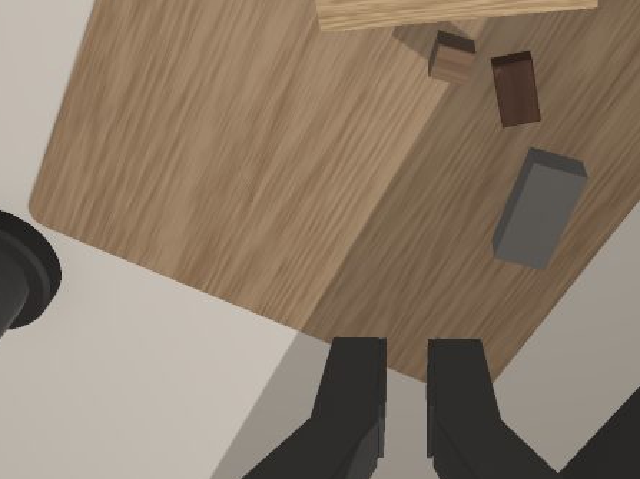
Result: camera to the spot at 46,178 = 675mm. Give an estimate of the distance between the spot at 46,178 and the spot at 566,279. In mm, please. Approximately 446mm.
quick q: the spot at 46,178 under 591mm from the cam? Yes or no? No.
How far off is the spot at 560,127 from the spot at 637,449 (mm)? Approximately 760mm.
